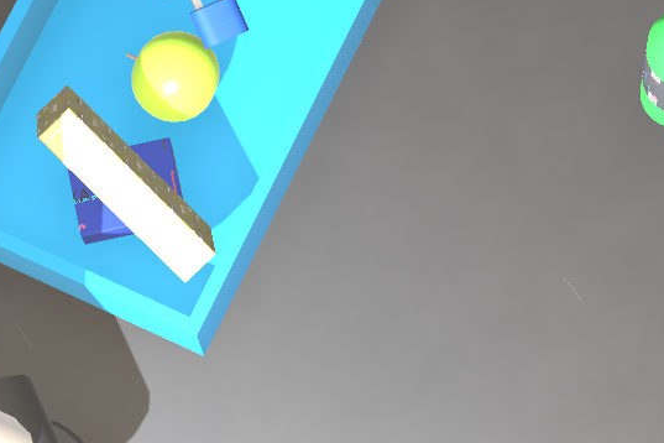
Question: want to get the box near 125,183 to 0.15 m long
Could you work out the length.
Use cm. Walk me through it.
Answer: Distance ≈ 269.8 cm
Opposite edges: (47, 105), (204, 262)
Apparent size = √((204 - 47)² + (262 - 105)²) = 222 px
Focal length ≈ 3350 px
Real size = distance · apparent size / focal length = 269.8 · 222 / 3350 = 17.9 cm
